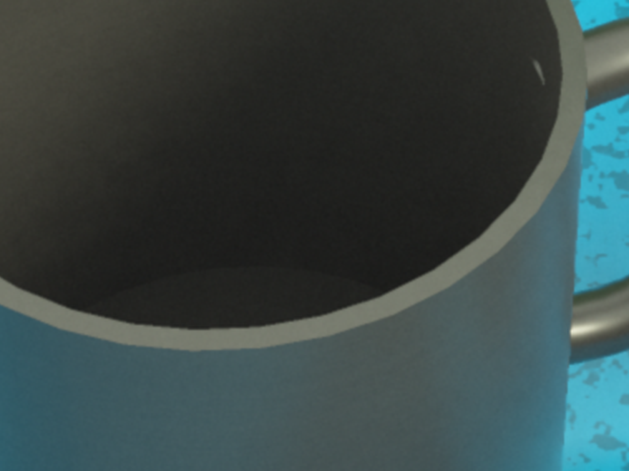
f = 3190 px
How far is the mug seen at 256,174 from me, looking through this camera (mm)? 467mm
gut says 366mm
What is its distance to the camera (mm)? 467mm
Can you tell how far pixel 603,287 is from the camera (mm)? 450mm
